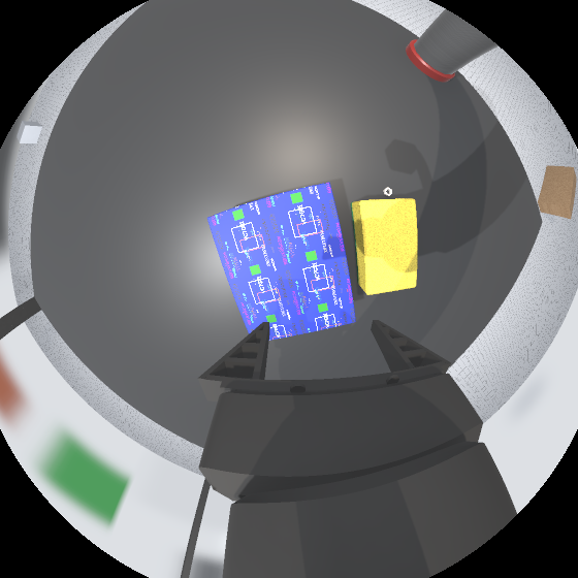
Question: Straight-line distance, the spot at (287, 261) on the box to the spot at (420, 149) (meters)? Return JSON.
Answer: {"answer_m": 0.242}

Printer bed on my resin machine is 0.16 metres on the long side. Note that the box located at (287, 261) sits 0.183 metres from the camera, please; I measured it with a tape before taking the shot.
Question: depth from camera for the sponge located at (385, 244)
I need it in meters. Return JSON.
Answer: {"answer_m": 0.182}

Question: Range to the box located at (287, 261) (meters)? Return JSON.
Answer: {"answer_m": 0.183}

